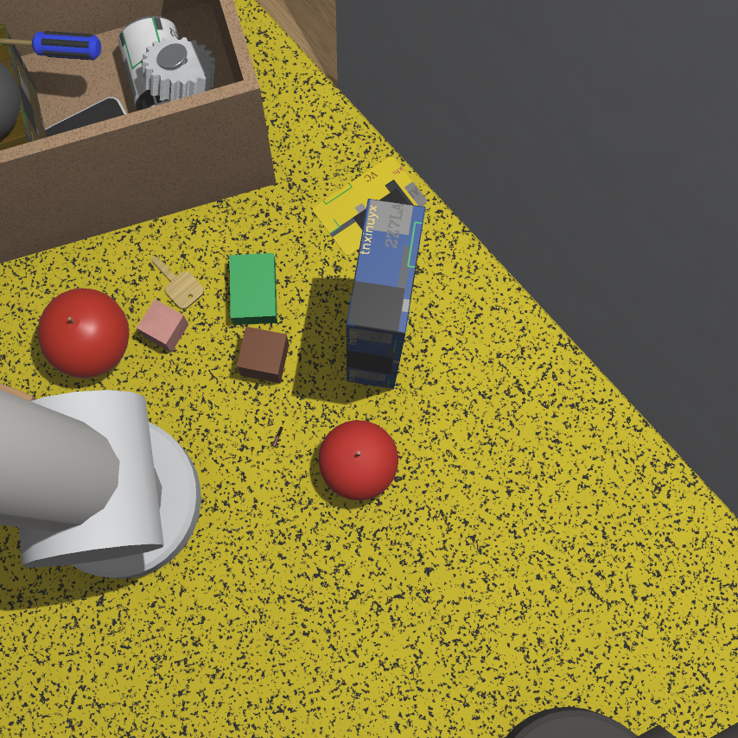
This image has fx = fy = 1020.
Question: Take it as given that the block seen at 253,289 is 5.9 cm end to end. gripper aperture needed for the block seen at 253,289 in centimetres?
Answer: 3.8 cm

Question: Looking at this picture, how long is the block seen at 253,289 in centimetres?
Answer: 5.9 cm

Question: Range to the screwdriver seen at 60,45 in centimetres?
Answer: 82.4 cm

